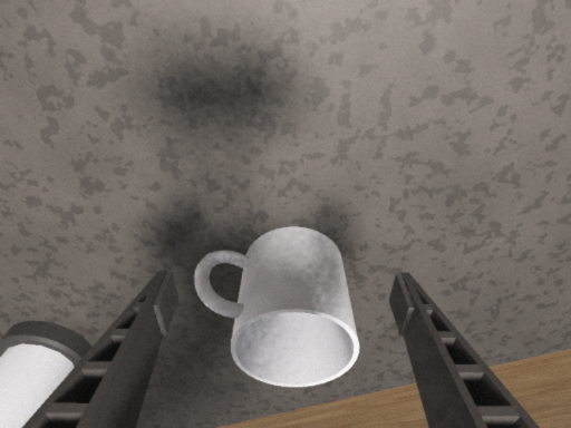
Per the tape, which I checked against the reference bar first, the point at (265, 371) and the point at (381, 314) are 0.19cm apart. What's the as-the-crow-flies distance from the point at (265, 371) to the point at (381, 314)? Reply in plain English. I think there's been a mix-up: it looks like 13.7cm, not 0.19cm.
